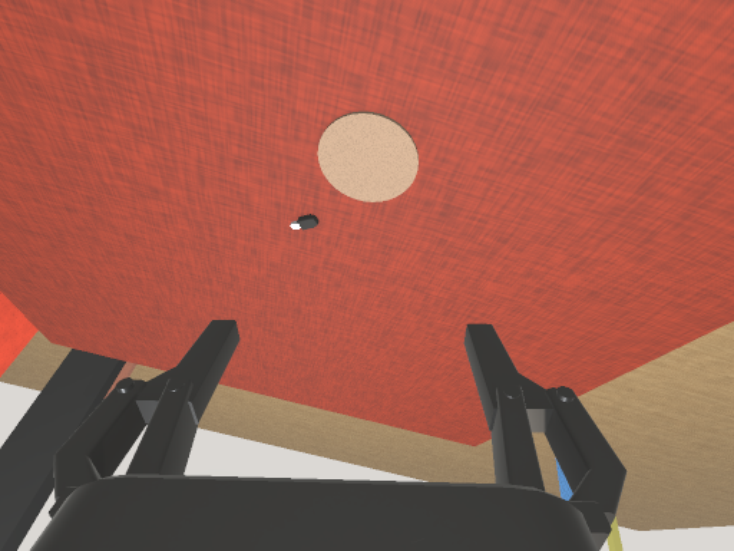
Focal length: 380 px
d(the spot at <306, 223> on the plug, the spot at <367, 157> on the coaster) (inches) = 4.6
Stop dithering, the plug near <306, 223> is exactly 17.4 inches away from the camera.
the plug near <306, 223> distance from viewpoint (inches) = 17.4
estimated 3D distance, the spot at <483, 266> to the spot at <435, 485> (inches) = 16.8
